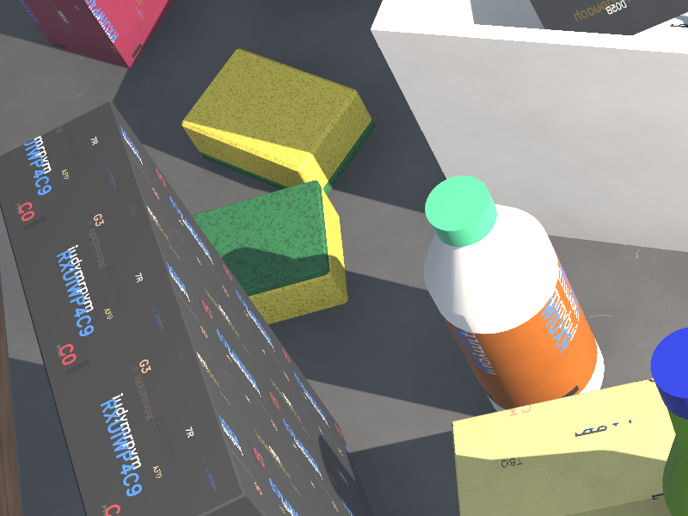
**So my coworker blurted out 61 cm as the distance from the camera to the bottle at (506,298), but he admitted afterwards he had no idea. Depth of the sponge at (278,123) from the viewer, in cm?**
Approximately 113.7 cm

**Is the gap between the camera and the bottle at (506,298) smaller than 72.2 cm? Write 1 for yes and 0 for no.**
0

